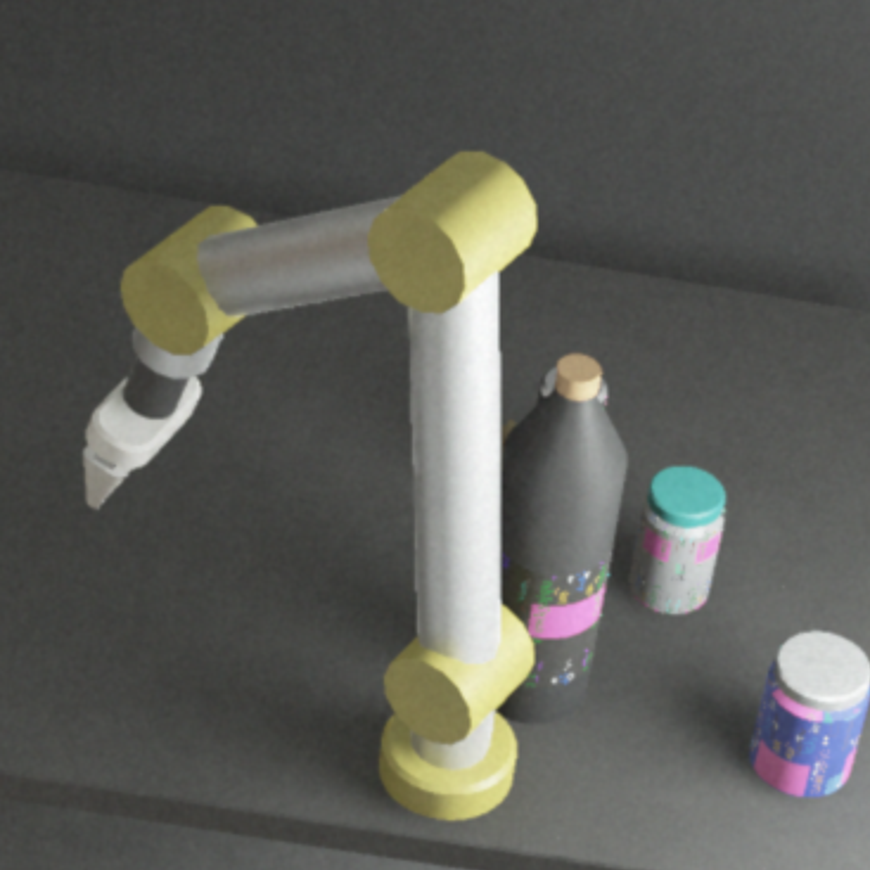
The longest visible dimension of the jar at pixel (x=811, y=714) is 12cm.
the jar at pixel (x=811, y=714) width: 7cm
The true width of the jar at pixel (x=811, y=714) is 7cm.
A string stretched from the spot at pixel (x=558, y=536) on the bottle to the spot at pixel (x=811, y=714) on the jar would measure 21cm.
